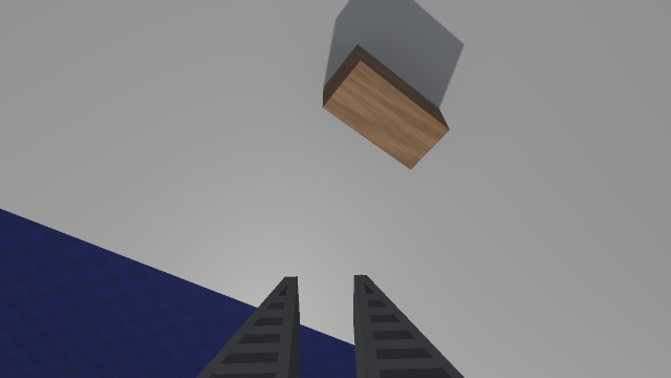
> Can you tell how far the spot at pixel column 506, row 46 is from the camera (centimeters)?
Roughly 21.5 centimeters
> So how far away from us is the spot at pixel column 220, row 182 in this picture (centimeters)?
Roughly 25.2 centimeters
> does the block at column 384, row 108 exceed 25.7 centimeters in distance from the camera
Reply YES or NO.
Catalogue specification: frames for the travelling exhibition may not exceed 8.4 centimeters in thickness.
NO
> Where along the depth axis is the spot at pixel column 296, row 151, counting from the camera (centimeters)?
Roughly 24.2 centimeters
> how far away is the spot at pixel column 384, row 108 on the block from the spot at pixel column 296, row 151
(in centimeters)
Roughly 5.8 centimeters
